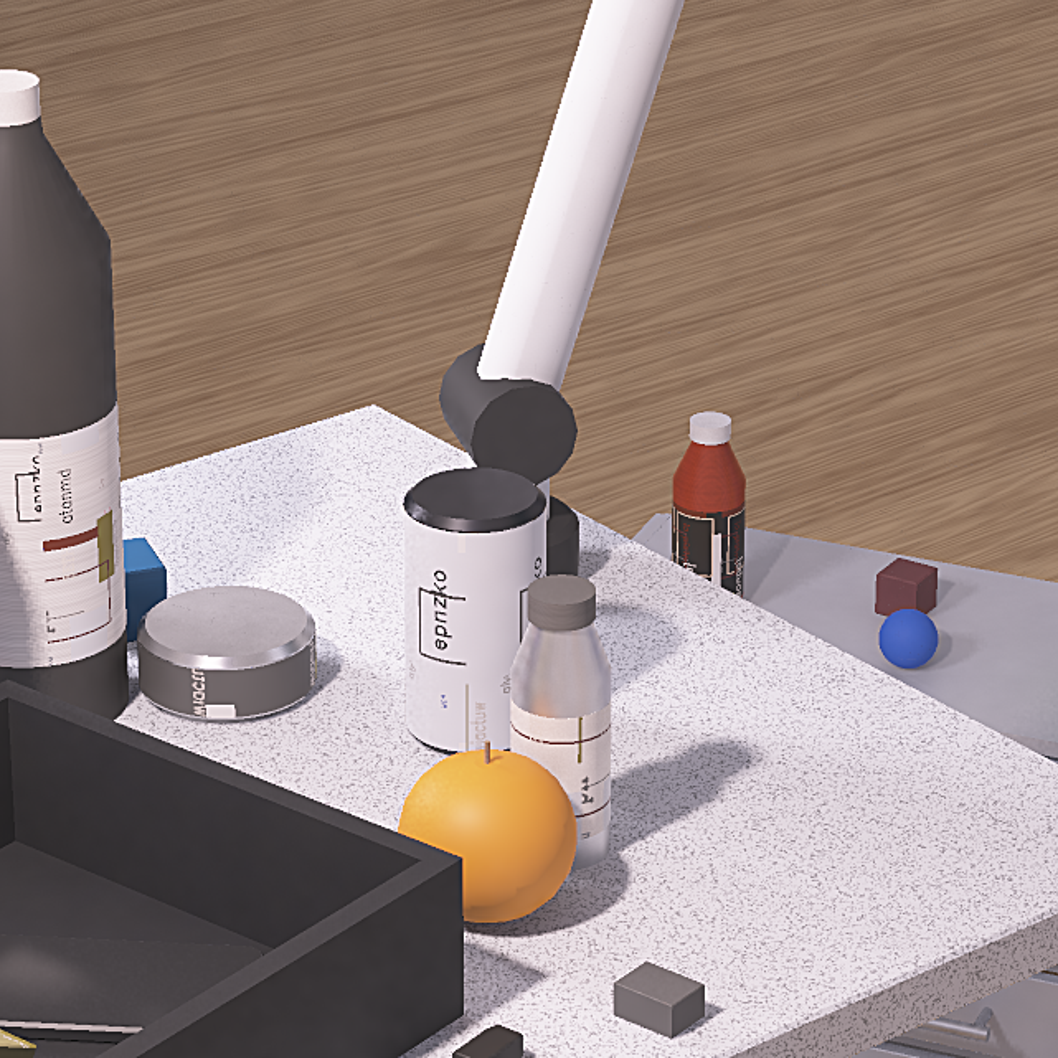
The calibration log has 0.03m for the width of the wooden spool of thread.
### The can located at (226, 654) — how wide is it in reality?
0.08m

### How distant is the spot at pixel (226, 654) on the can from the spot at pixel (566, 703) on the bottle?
0.22m

